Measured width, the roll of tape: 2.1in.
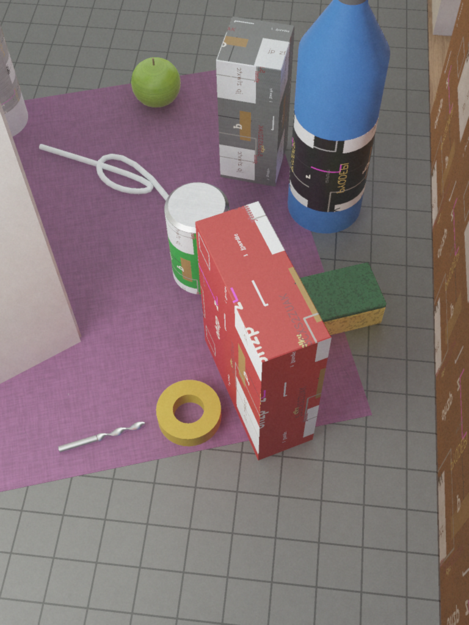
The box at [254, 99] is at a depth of 28.5in.
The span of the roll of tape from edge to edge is 2.1in.
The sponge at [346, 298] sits 27.9in from the camera.
